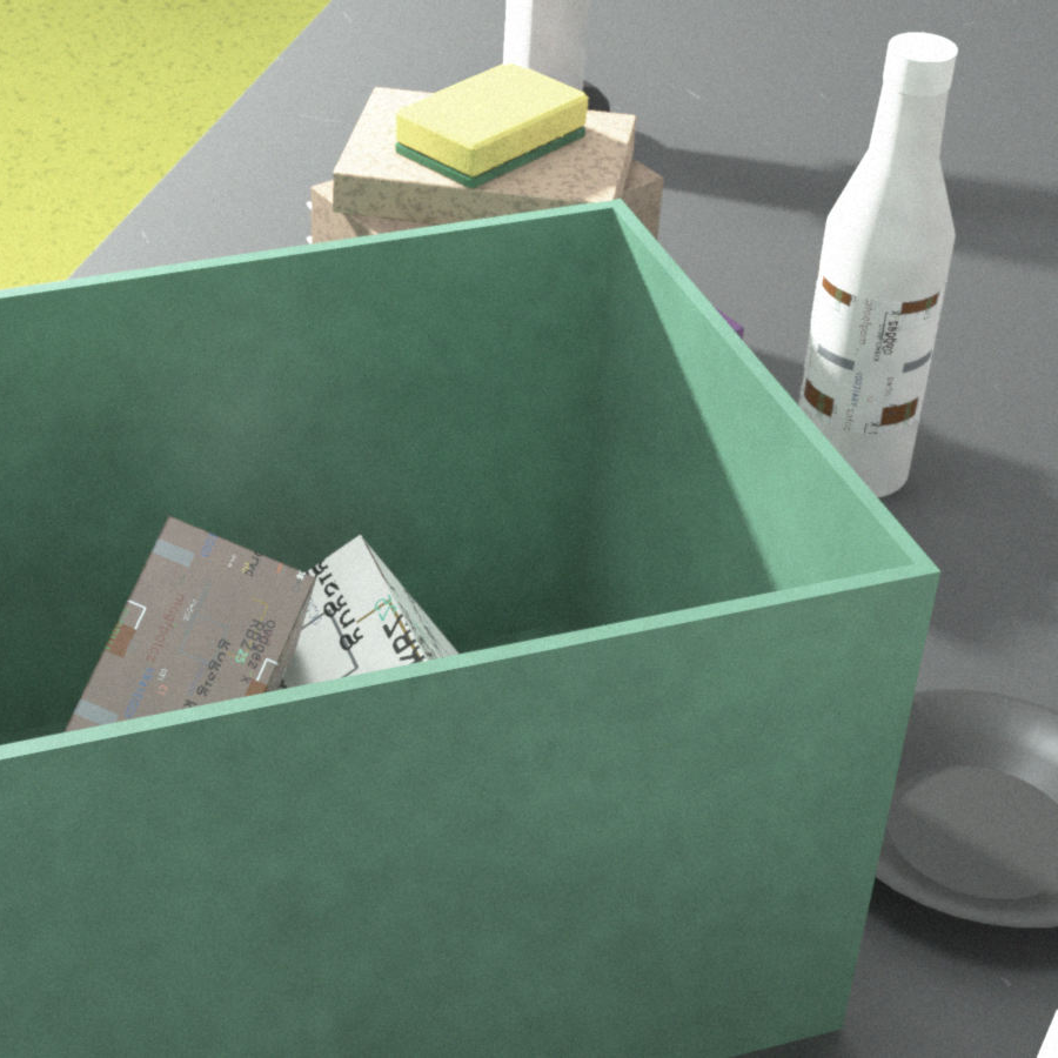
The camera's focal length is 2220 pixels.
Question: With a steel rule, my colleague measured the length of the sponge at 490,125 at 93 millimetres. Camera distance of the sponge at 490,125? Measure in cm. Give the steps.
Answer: Physical size = 9.3 cm (your figure)
Endpoints: (411, 159), (575, 89)
Size in pixels = √((575 - 411)² + (159 - 89)²) = 178 px
Depth = focal length · physical size / size in pixels = 2220 · 9.3 / 178 = 116.0 cm
